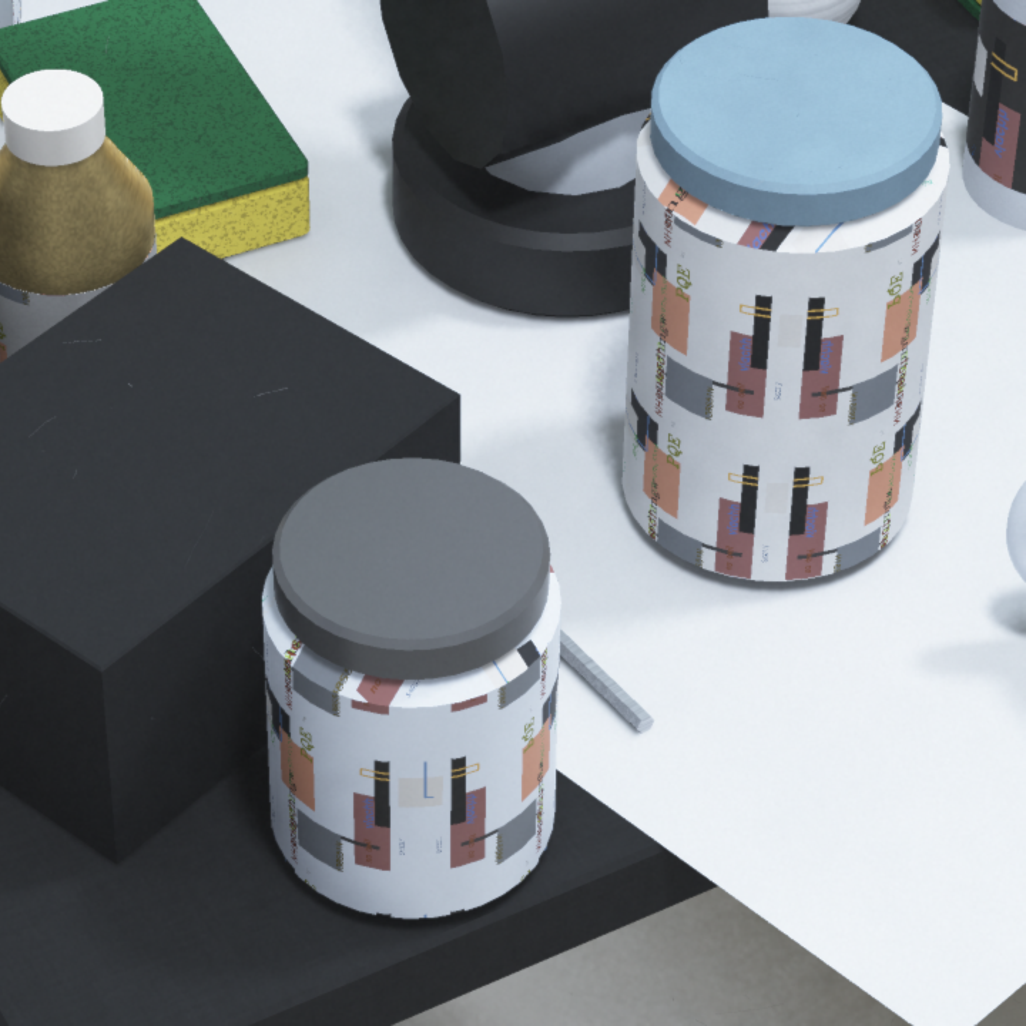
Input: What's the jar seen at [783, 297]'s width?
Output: 8.8 cm.
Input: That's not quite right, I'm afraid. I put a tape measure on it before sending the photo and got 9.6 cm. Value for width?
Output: 9.6 cm.
